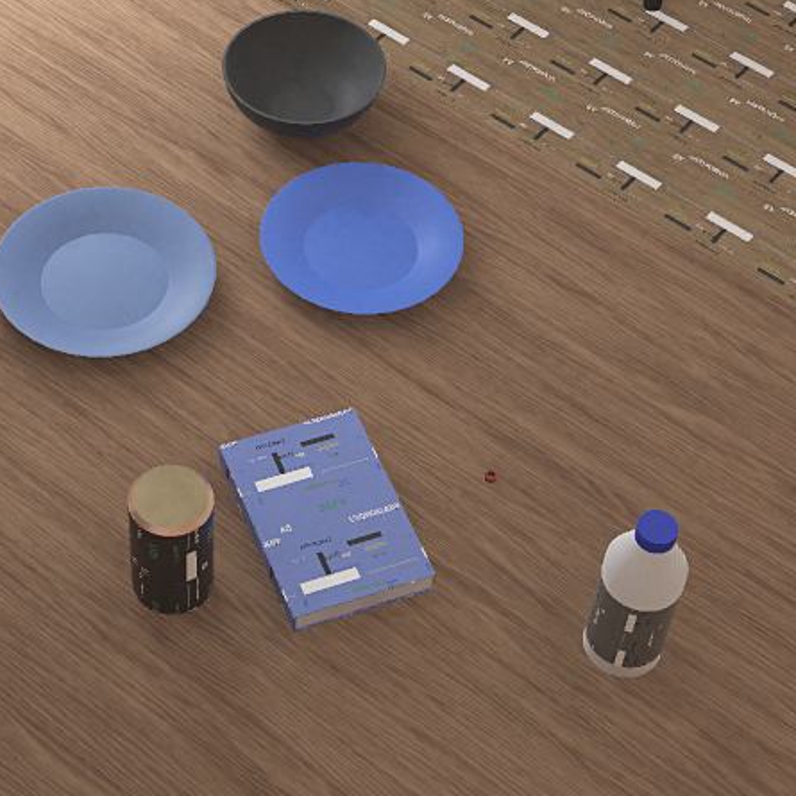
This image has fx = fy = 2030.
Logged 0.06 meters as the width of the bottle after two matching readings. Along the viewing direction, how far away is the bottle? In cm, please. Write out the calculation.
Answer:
True size: about 6.0 cm (your figure)
Edge pixels: (599, 580), (677, 606)
Apparent size = sqrt((677 - 599)^2 + (606 - 580)^2) = 82 px
Distance from the camera = focal length * true size / apparent size = 2030 * 6.0 / 82 = 148.5 cm
